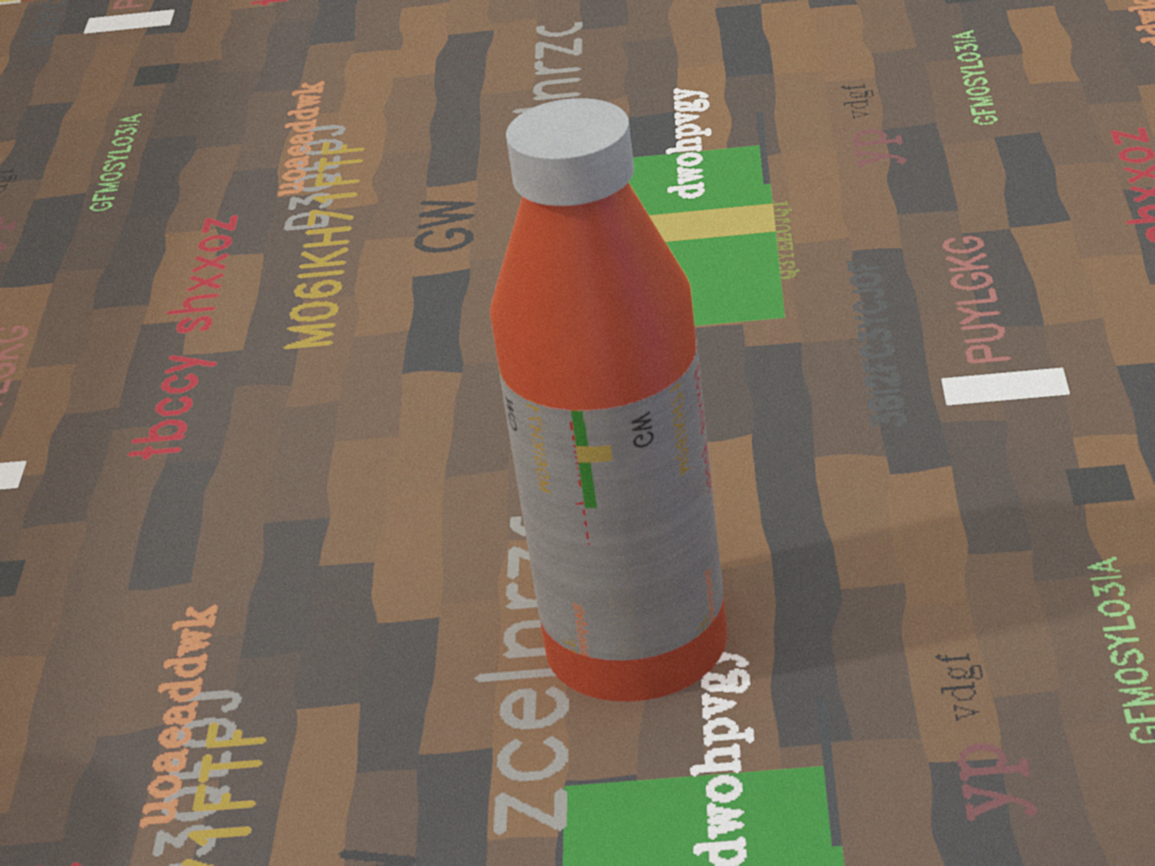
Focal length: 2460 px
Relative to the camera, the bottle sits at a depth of 24.2 inches.
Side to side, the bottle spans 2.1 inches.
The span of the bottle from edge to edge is 2.1 inches.
